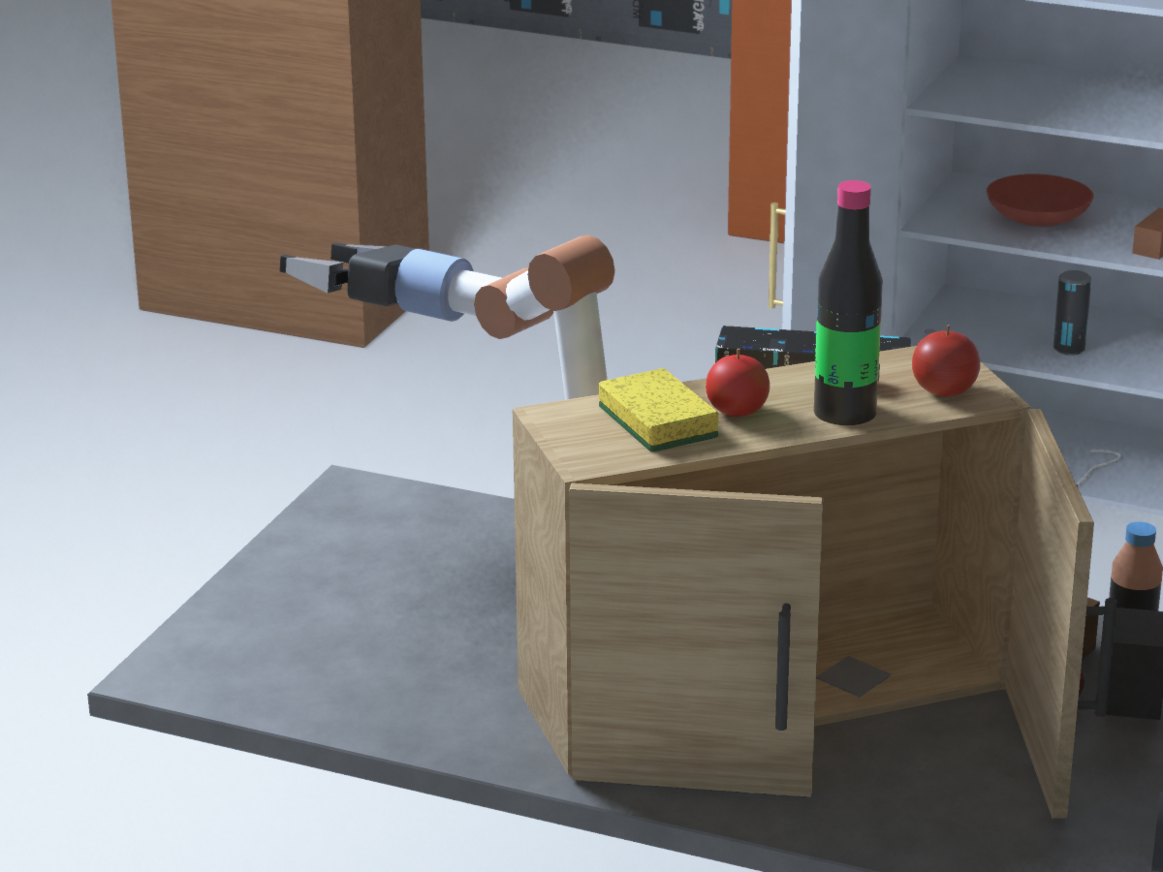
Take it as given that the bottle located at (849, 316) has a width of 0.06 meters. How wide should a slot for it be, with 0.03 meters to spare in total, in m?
0.09 meters

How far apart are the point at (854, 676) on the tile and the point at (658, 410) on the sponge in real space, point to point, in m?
0.4 meters

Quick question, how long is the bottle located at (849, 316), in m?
0.24 meters

